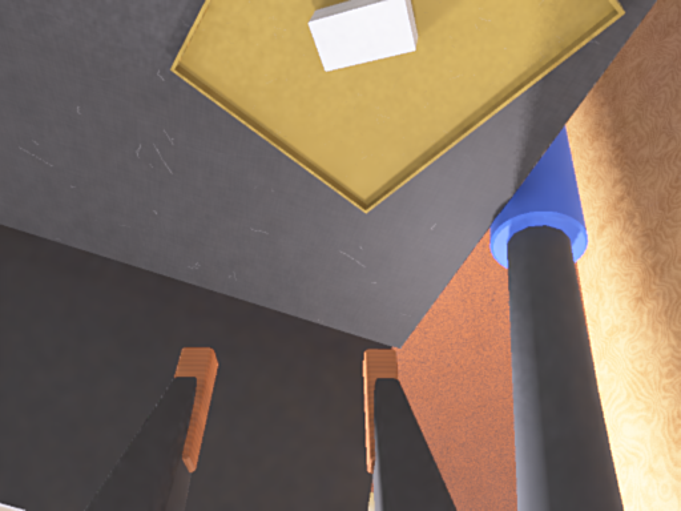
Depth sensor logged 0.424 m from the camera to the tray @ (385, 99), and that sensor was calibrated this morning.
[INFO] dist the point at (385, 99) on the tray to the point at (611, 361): 0.635 m
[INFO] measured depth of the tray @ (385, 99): 0.424 m
